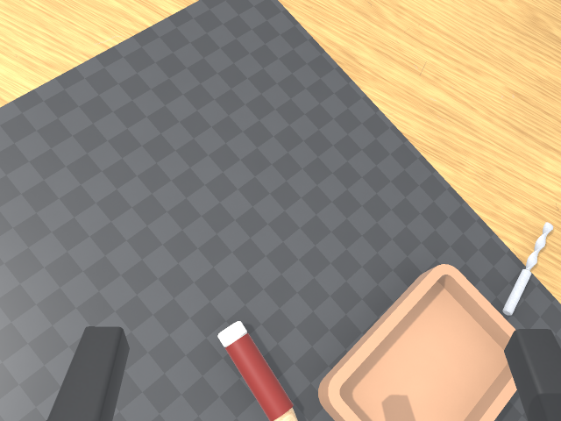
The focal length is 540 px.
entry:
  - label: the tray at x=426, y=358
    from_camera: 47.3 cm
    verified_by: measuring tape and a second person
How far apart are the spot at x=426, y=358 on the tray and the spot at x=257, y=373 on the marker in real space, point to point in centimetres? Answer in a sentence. I get 15.4 cm.
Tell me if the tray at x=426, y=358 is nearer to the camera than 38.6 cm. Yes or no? no
